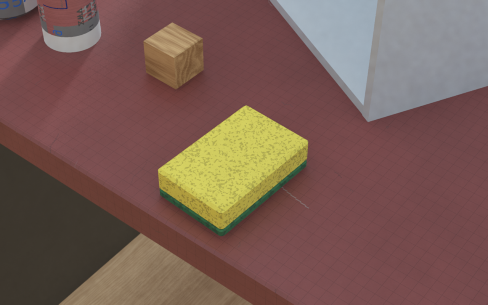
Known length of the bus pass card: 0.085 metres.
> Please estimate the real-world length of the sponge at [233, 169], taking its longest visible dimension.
0.092 metres
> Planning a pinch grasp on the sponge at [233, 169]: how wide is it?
0.062 metres
